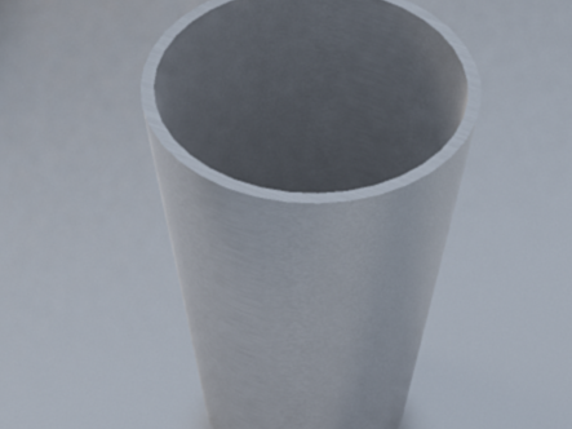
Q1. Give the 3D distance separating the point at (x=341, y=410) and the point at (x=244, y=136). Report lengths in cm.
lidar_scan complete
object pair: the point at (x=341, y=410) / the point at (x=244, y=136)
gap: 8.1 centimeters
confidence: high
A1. 8.1

